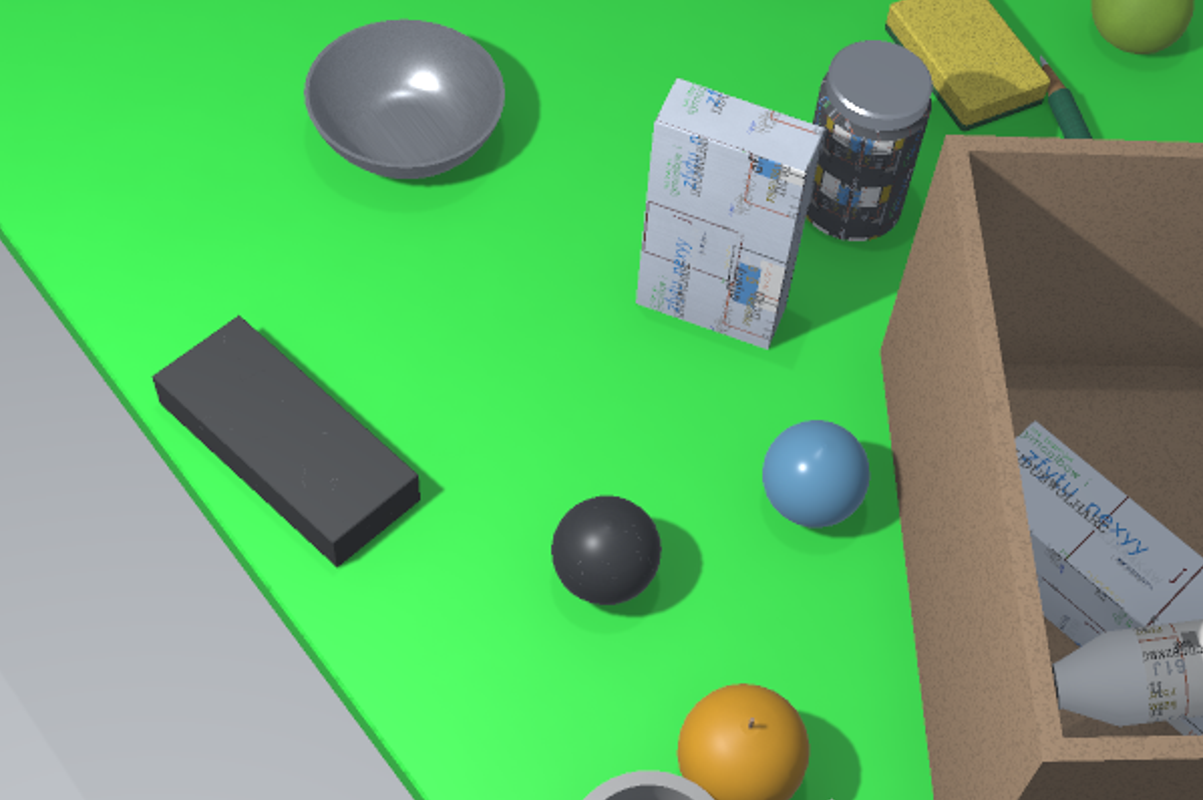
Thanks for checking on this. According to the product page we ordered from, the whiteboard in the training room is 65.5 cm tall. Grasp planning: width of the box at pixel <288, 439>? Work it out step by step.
Distance ~ 110.3 cm
Edges: (246, 481), (327, 394)
Size in the image = sqrt((327 - 246)**2 + (481 - 394)**2) = 119 px
Focal length ~ 1830 px
Real size = distance * size in the image / focal length = 110.3 * 119 / 1830 = 7.2 cm
